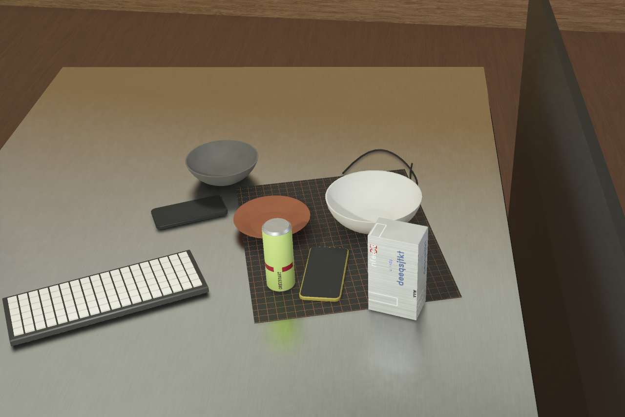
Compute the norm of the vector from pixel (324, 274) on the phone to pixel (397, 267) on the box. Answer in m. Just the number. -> 0.2
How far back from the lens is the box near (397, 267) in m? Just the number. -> 1.53
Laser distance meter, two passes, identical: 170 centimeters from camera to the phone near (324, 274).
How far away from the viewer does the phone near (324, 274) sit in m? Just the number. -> 1.7
